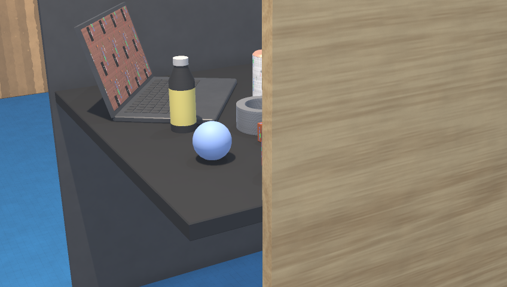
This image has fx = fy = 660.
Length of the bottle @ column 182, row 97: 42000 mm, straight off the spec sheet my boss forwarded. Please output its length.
About 152 mm, going by the photo. Is 42000 mm a typo?
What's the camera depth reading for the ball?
I'd estimate 1128 mm.
